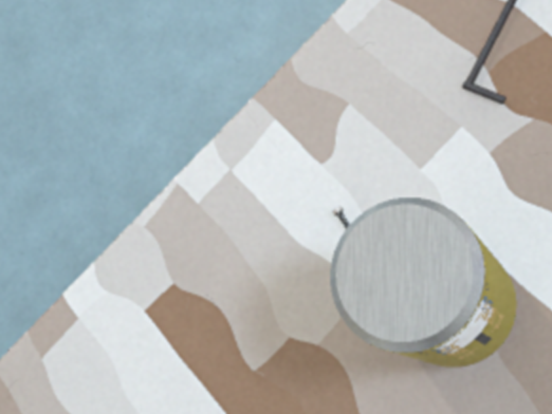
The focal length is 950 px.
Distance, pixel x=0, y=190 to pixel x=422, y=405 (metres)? 1.313m.
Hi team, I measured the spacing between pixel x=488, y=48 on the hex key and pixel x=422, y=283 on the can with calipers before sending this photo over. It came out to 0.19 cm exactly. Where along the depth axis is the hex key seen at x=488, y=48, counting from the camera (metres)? 0.525m.
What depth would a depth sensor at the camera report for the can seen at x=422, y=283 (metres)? 0.391m.
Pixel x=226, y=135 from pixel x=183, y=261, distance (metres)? 0.08m.
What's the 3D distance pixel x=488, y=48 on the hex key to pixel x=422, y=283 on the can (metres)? About 0.188m, going by the photo. Is 0.19 cm a typo?
